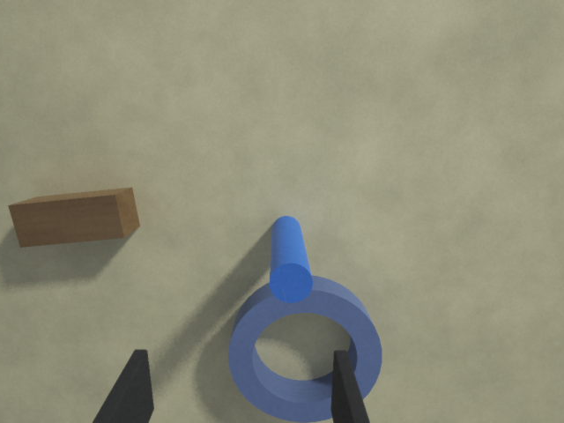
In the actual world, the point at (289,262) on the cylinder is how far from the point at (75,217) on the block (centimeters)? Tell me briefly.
Around 15.1 cm.
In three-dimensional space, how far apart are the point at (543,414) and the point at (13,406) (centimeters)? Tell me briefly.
~44.7 cm
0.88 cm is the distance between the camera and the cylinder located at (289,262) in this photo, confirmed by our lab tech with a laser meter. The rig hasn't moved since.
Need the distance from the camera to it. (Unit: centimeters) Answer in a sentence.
About 16.8 cm, going by the photo. Is 0.88 cm a typo?
